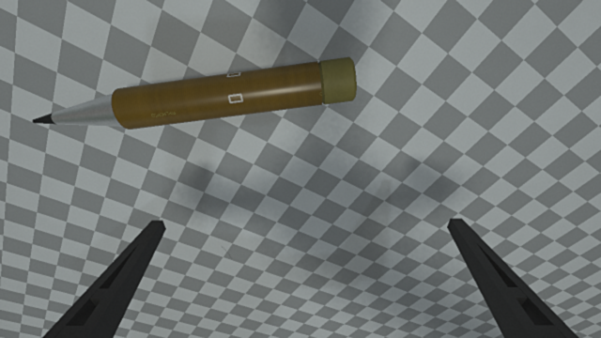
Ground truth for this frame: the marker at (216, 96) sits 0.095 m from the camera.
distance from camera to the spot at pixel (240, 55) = 0.102 m
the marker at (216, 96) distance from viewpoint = 0.095 m
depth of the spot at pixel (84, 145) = 0.12 m
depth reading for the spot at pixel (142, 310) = 0.19 m
